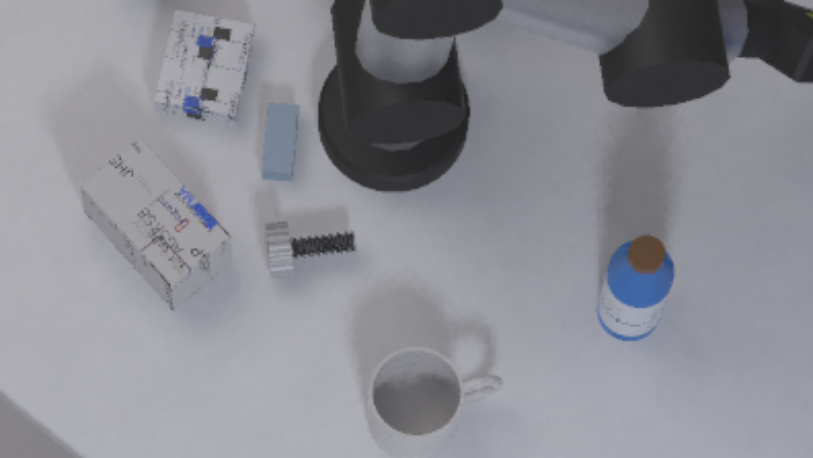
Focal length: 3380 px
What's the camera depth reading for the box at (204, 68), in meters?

2.99 m.

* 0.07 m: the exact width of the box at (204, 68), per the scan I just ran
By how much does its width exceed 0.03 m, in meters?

0.04 m.

